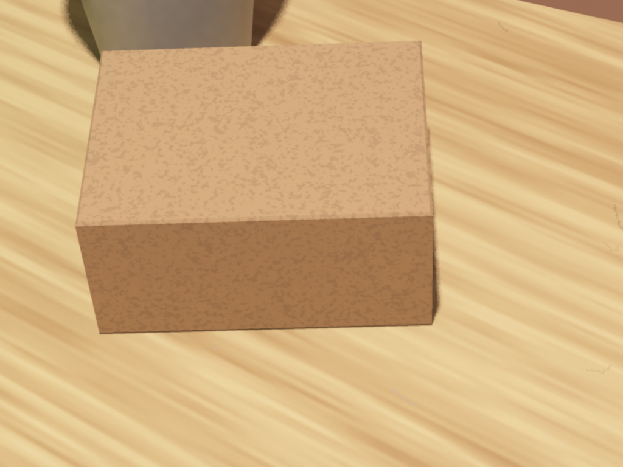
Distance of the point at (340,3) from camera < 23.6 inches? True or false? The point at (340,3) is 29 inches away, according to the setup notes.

false

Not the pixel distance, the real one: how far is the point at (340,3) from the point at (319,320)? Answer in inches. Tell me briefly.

Straight line: 7.8 inches.

